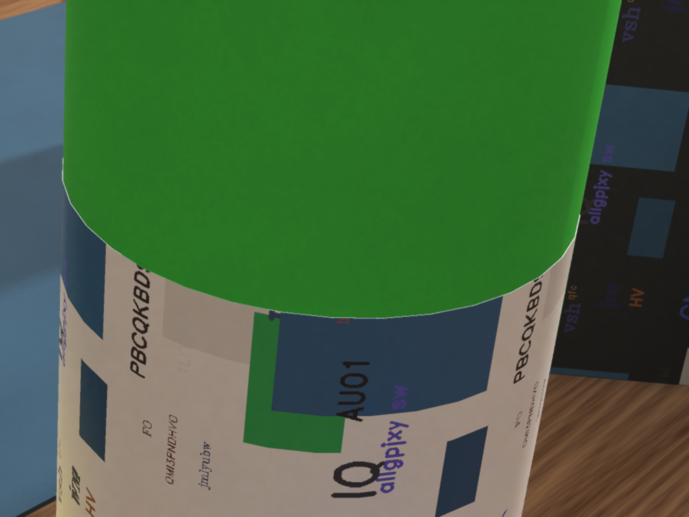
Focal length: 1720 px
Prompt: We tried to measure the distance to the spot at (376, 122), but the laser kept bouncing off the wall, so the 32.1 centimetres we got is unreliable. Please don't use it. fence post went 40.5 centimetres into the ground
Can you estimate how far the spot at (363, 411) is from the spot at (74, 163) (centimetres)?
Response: 6 centimetres.

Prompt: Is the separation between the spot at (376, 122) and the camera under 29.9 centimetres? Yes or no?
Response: Yes.

